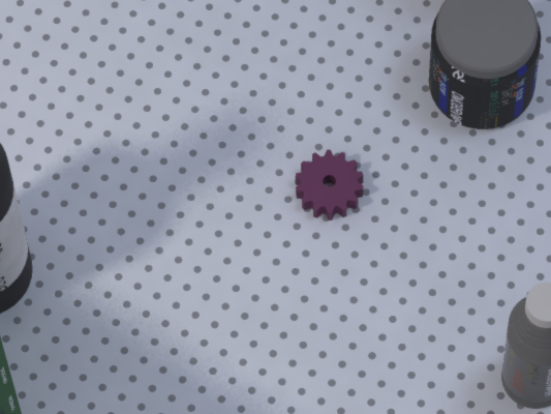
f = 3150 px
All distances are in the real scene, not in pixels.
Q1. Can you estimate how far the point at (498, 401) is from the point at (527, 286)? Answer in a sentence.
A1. Measured in 3D, the distance from the point at (527, 286) to the point at (498, 401) is 0.3 ft.

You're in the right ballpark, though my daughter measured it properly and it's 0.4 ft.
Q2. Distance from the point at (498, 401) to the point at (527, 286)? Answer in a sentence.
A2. The 3D distance between the point at (527, 286) and the point at (498, 401) comes to 0.4 ft.

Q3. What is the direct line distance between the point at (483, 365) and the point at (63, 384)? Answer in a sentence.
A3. Taking depth into account, the point at (483, 365) and the point at (63, 384) are 1.3 ft apart.

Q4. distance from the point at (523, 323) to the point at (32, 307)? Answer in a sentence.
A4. A string stretched from the point at (523, 323) to the point at (32, 307) would measure 1.6 ft.

